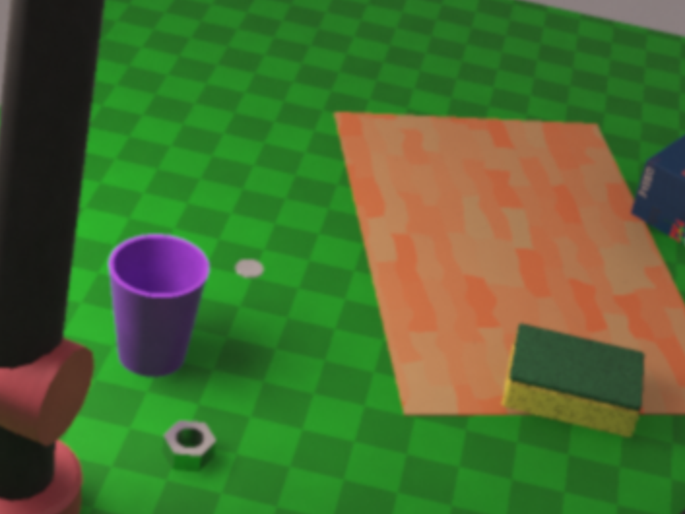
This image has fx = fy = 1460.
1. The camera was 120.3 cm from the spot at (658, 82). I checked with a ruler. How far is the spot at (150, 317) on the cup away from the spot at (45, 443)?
About 13.3 cm.
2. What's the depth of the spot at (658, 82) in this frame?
120.3 cm.
